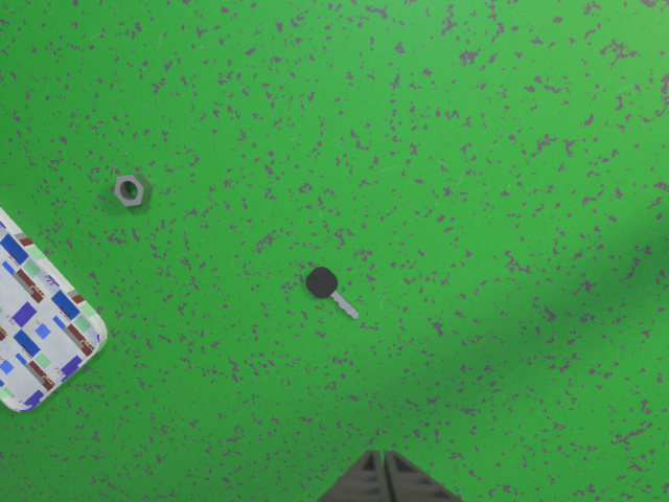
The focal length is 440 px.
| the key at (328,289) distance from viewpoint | 37.5 cm |
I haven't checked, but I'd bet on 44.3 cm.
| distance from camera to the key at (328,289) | 37.5 cm |
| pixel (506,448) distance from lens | 38.9 cm |
